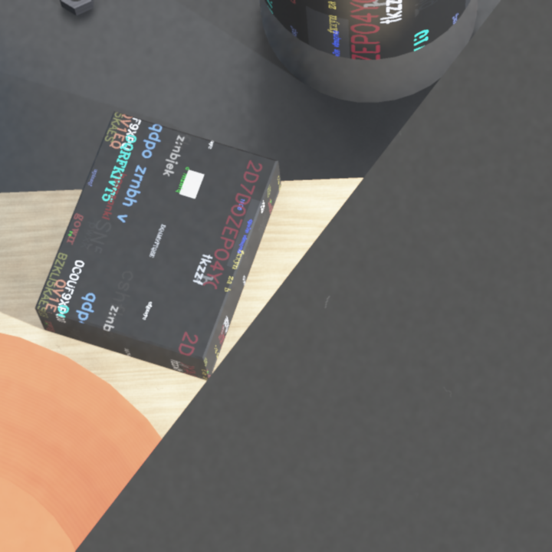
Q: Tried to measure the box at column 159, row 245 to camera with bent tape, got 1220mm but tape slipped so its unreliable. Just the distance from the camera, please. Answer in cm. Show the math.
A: True size ~ 7.0 cm
Edges: (73, 212), (247, 277)
Size in the image = sqrt((247 - 73)**2 + (277 - 212)**2) = 186 px
Focal length ~ 2330 px
Depth = focal length * true size / size in the image = 2330 * 7.0 / 186 = 87.7 cm
